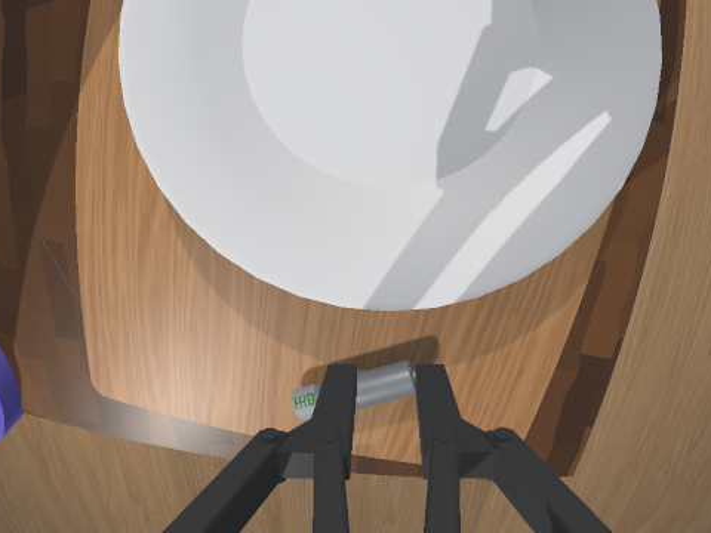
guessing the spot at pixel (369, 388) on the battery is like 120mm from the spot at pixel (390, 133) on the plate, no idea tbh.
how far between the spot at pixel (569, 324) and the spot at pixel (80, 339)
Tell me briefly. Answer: Around 220mm.
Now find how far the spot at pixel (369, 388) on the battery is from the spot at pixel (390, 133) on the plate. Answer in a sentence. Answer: The distance is about 95mm.
